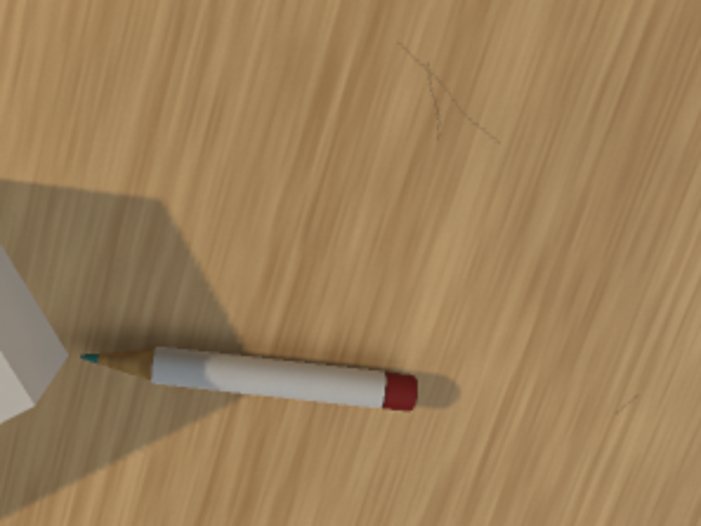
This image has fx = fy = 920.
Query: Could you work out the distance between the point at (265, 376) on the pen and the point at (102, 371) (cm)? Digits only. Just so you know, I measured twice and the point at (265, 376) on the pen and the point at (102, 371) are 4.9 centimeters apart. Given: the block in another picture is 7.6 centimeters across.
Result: 4.9
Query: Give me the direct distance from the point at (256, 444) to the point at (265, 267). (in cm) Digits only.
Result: 5.4
